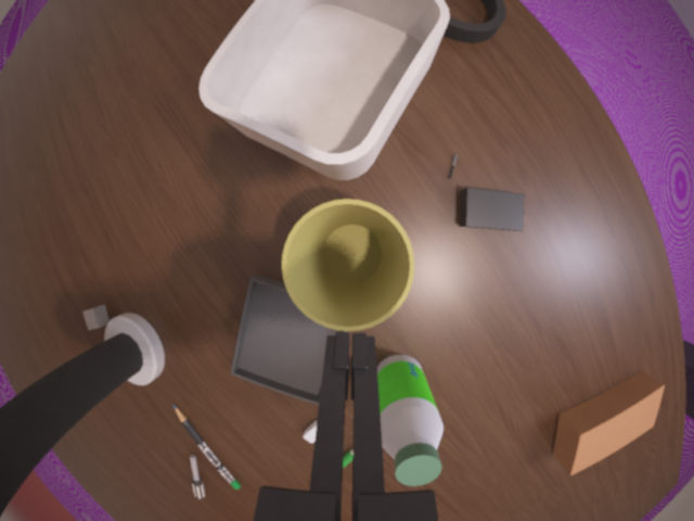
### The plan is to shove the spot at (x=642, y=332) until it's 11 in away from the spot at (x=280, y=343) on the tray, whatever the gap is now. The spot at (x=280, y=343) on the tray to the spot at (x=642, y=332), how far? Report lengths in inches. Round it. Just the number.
19

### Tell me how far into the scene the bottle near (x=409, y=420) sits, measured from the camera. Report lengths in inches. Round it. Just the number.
7

